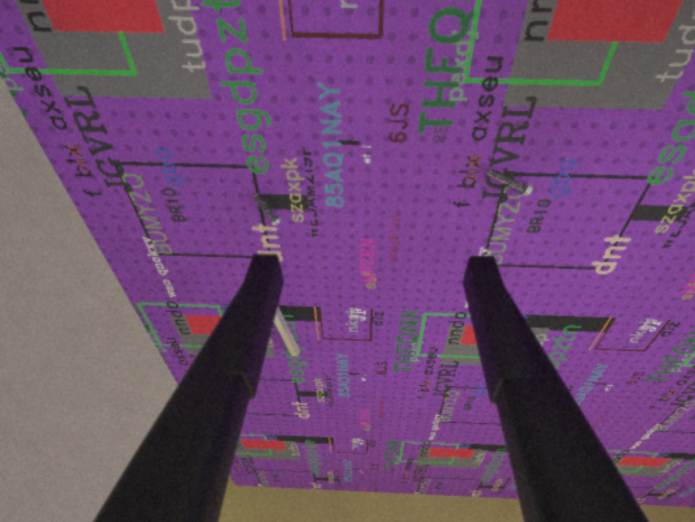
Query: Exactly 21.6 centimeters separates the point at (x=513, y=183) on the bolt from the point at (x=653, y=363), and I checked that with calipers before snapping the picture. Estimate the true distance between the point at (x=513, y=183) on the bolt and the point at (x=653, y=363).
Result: Straight line: 21.6 centimeters.
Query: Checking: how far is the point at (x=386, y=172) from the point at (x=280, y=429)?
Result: 31.3 centimeters
